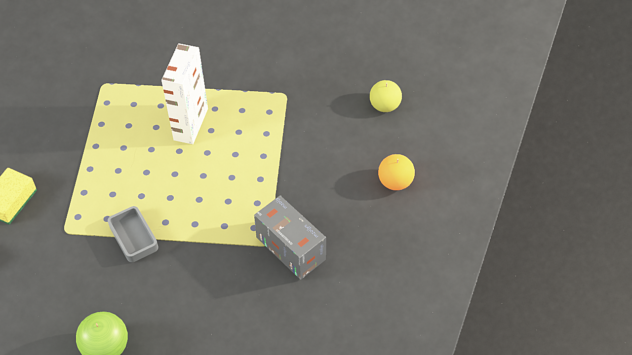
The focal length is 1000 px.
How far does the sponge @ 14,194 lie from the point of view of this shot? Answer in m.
1.79 m
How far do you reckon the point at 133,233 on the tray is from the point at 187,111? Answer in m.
0.24 m
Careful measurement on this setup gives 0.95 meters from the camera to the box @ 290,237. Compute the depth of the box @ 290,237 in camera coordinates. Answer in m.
0.95 m
